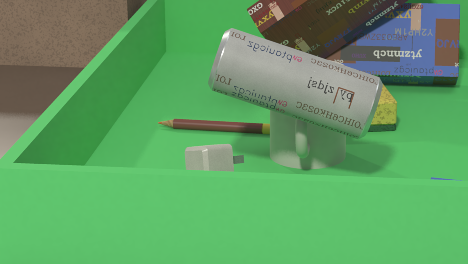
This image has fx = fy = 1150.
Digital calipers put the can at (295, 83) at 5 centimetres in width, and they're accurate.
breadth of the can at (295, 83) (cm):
5
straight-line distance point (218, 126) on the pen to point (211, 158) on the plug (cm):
21
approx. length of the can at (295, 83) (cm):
13
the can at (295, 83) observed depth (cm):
87
